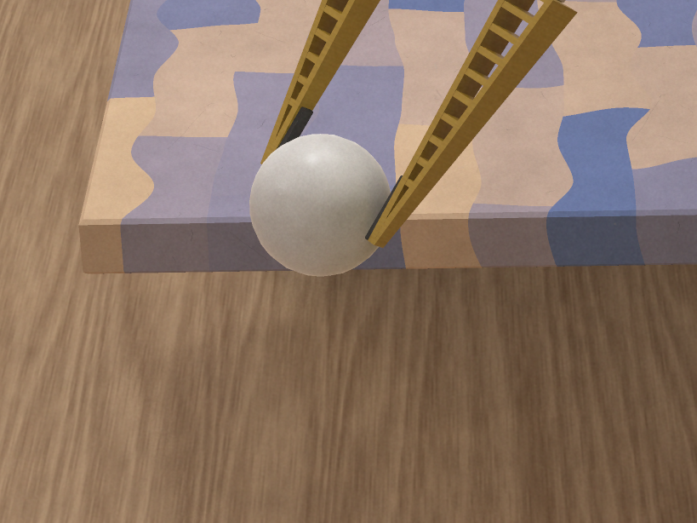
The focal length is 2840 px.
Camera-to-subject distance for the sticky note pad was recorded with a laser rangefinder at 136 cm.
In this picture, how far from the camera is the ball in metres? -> 1.101
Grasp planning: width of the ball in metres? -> 0.051
